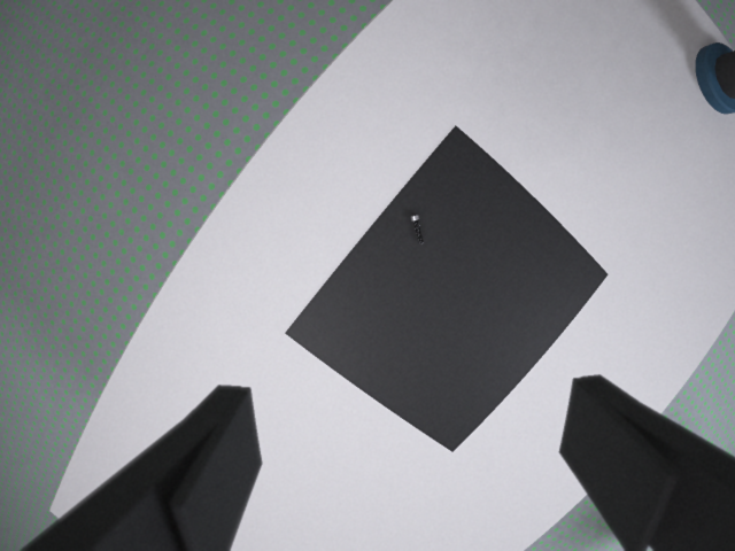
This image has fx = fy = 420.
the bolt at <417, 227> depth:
14.6in
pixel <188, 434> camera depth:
2.8in
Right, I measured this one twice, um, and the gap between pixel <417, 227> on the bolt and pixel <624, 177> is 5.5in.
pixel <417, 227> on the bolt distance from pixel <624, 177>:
5.5in
